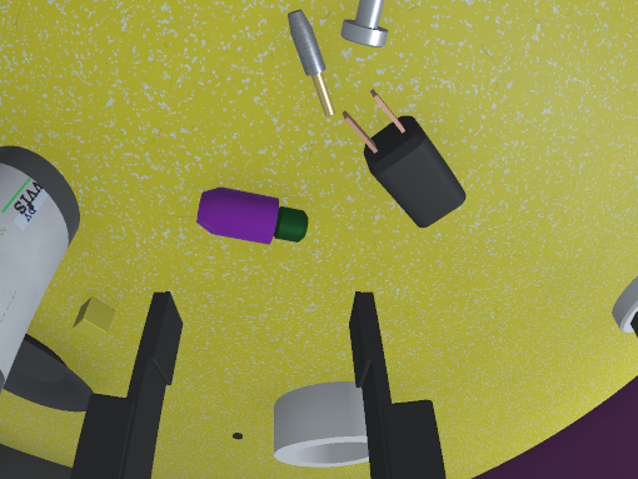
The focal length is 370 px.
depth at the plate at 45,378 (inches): 11
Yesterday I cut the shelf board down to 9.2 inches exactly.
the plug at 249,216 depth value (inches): 5.7
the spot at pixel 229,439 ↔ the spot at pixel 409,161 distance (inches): 15.7
